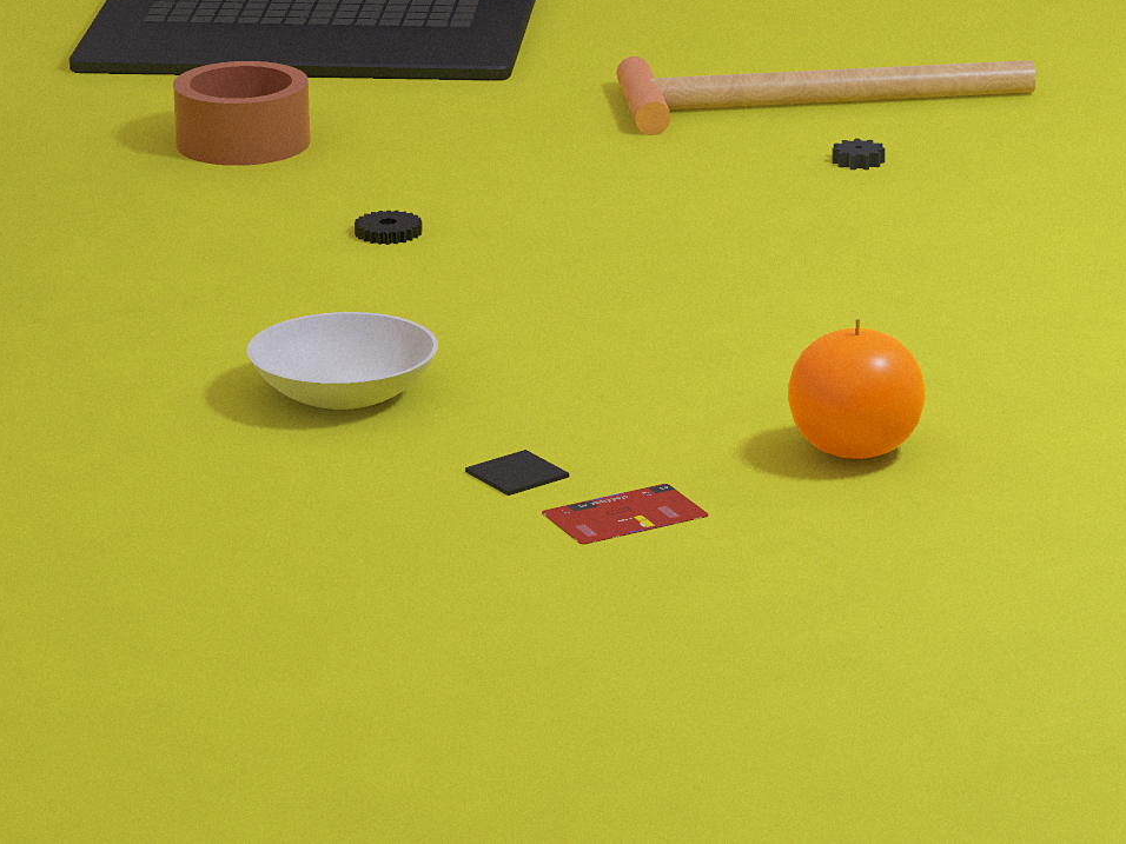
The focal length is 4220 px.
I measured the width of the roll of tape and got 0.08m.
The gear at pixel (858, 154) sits 2.5m from the camera.
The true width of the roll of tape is 0.08m.
